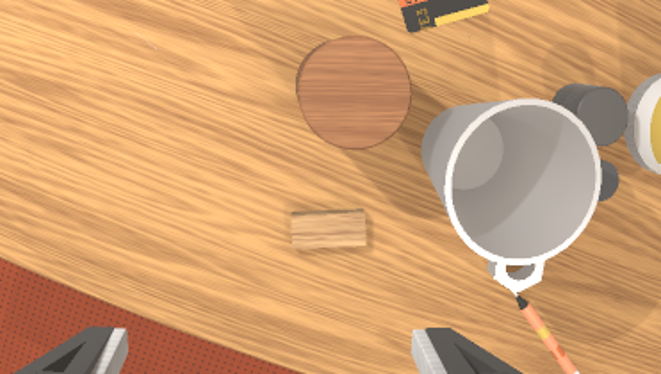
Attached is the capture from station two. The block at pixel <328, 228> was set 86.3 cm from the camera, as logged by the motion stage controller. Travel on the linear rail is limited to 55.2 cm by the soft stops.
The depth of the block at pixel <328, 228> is 86.3 cm.
